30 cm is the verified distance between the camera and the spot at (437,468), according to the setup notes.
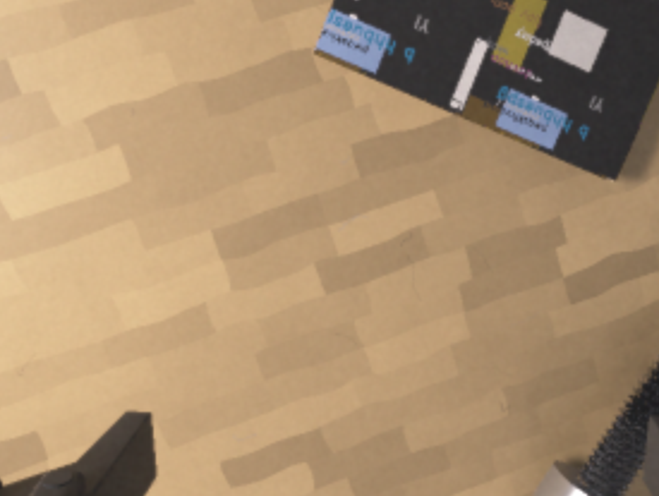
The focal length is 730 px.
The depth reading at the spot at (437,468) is 30 cm.
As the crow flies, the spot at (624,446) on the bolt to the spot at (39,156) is 24.1 cm.
